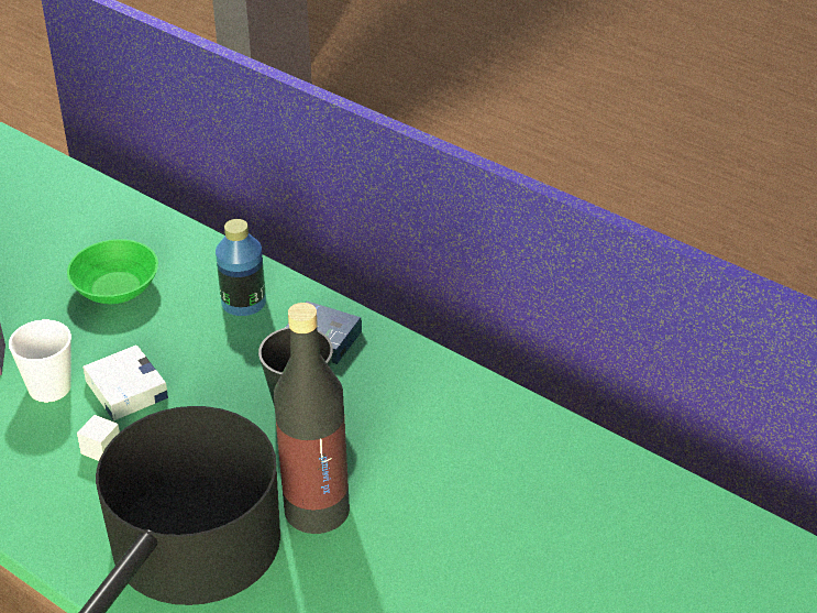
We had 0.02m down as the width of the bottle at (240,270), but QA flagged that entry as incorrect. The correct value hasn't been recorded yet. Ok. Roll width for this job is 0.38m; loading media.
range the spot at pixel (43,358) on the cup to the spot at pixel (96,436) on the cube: 0.18m
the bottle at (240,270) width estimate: 0.06m
